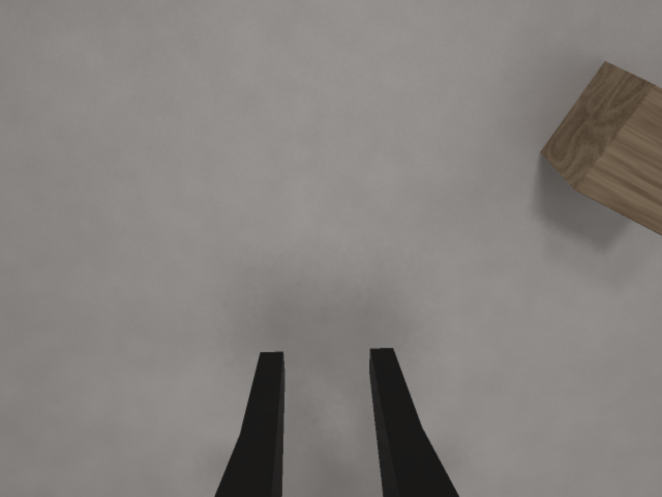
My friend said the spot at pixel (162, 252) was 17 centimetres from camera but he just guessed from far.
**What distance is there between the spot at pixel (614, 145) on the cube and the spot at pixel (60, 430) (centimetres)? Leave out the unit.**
23

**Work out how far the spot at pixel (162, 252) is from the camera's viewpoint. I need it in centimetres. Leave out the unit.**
19

